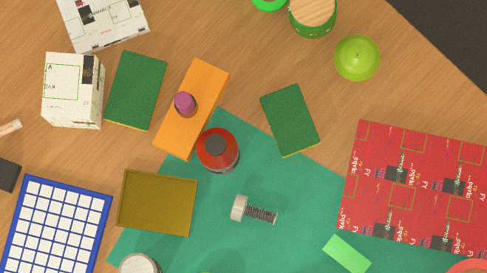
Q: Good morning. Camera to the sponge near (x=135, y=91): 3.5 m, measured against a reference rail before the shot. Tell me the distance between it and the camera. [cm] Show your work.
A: Distance = 350.0 cm (given)
Answer: 350.0 cm
